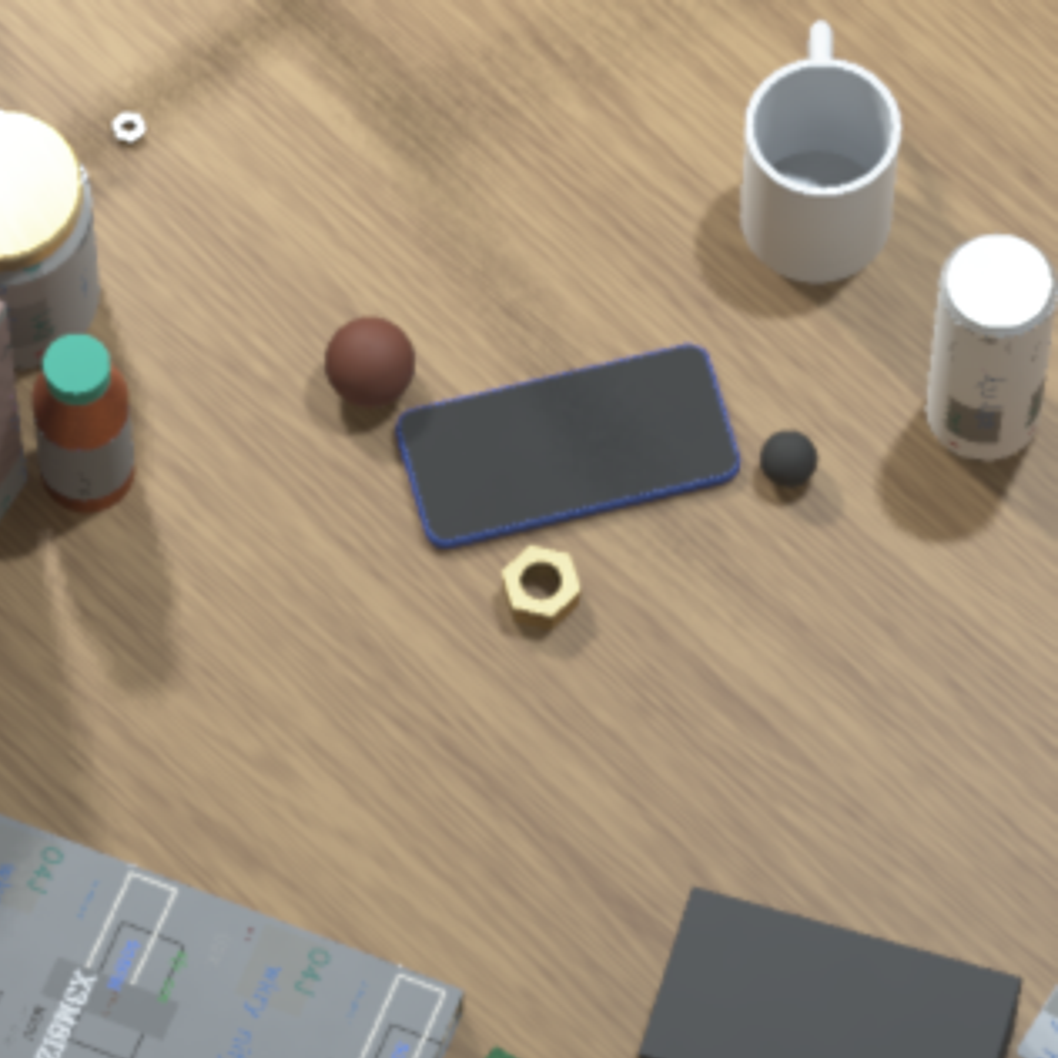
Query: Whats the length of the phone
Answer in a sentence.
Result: The longest visible dimension of the phone is 0.15 m.
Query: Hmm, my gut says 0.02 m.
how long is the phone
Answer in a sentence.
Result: The true length of the phone, not its pixel size, is 0.15 m.
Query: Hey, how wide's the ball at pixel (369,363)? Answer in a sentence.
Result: For the ball at pixel (369,363), the width is 0.04 m.
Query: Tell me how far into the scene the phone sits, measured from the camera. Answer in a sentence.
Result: The distance from the camera to the phone is 3.83 m.
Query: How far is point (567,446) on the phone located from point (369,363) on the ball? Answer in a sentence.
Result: The vector from point (567,446) on the phone to point (369,363) on the ball has a length of 0.1 m.
